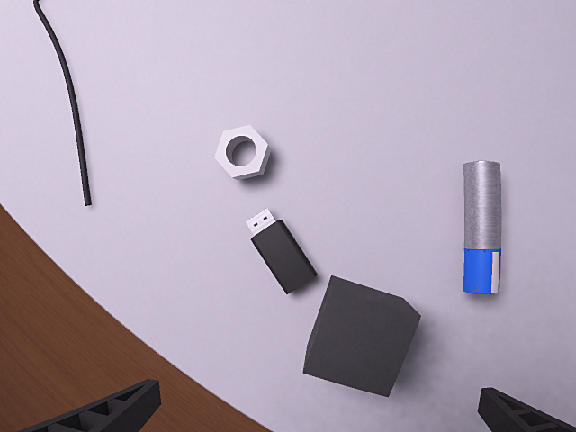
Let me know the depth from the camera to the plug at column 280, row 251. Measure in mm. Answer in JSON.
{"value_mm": 200}
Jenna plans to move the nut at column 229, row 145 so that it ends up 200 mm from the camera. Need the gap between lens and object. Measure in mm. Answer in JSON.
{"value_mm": 204}
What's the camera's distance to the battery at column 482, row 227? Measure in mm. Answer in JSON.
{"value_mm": 179}
